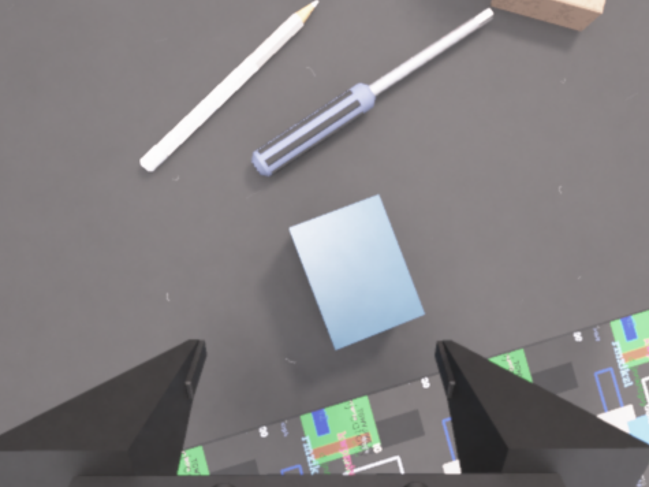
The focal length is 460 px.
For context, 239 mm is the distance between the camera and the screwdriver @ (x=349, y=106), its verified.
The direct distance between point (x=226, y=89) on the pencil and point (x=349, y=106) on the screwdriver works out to 65 mm.
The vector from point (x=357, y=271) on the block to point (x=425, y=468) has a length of 775 mm.
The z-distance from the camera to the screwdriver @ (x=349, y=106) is 239 mm.
